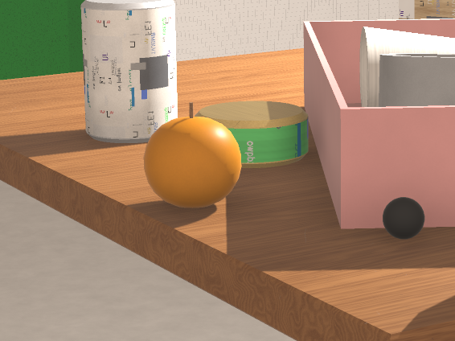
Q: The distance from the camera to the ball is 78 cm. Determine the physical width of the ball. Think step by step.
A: Depth ≈ 78.0 cm, as given
Edge pixels: (383, 218), (424, 218)
Size in the image = 424 − 383 = 41 px
Focal length ≈ 1500 px
Physical size = depth × size in the image ÷ focal length = 78.0 × 41 ÷ 1500 = 2.1 cm
